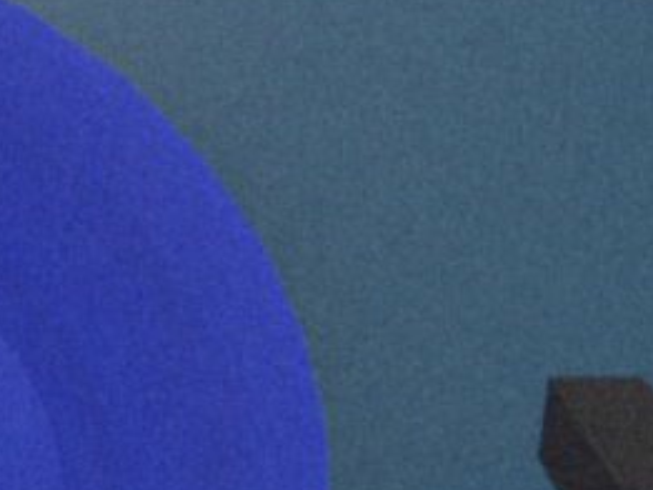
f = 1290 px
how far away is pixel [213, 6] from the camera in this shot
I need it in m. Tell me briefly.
Roughly 0.2 m.

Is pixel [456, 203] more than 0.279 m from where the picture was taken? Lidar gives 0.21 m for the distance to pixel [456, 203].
No.

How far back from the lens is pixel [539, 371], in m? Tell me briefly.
Depth: 0.223 m.

